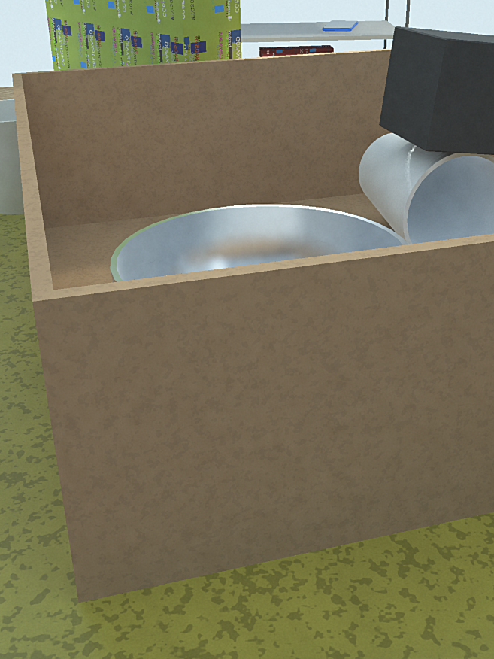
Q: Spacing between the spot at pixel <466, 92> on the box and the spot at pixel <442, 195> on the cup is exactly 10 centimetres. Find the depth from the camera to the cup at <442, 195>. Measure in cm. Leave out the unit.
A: 48.2
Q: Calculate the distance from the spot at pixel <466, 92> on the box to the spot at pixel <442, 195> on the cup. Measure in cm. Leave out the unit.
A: 10
